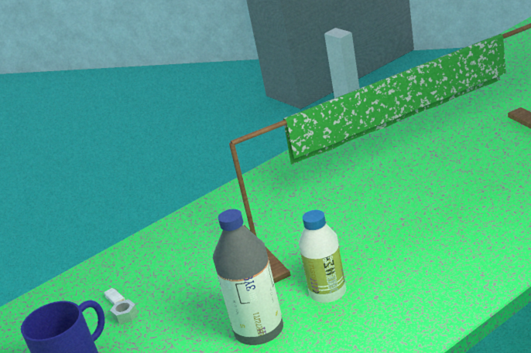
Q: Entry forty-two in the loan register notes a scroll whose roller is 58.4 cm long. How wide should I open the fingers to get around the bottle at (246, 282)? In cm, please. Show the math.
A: Depth ≈ 110.5 cm
Opposite edges: (219, 283), (270, 270)
Size in pixels = sqrt((270 - 219)^2 + (283 - 270)^2) = 53 px
Focal length ≈ 860 px
Actual size = depth * size in pixels / focal length = 110.5 * 53 / 860 = 6.8 cm
